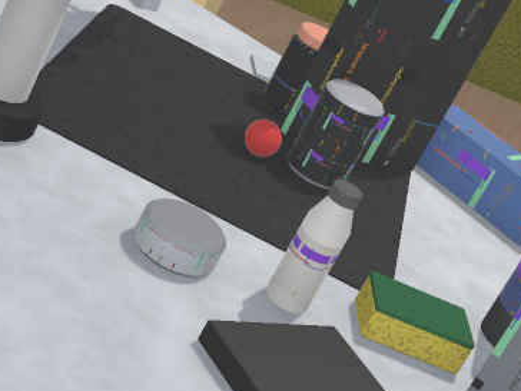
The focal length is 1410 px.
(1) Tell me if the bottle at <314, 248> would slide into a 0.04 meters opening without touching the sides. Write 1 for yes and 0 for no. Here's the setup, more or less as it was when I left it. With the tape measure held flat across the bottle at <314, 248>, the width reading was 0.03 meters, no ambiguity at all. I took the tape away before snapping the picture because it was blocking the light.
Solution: 1
